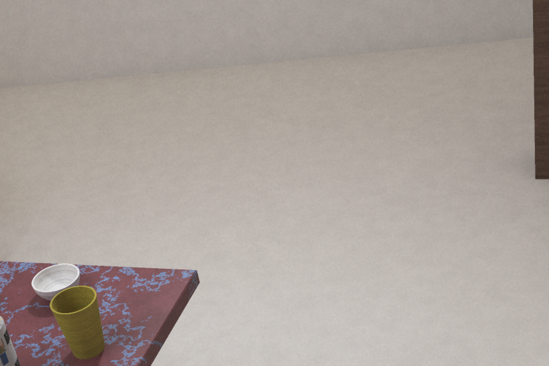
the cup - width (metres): 0.06
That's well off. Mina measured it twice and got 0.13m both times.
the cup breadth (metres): 0.13
